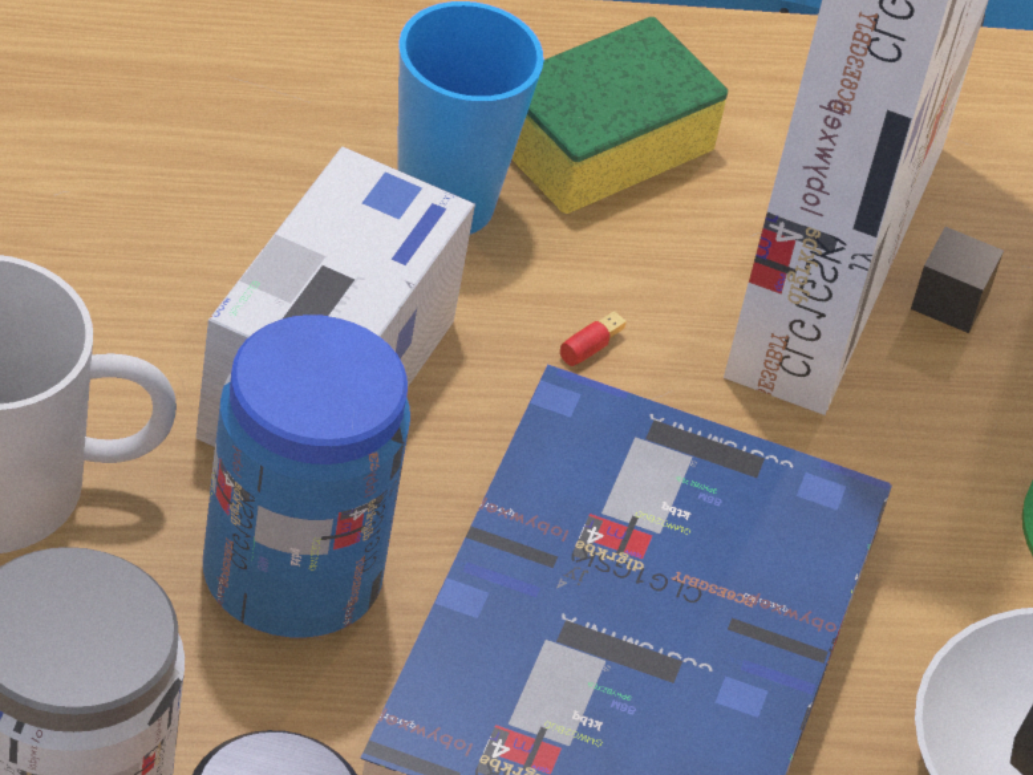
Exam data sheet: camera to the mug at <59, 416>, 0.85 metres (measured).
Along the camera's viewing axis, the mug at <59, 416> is 0.85 metres out.
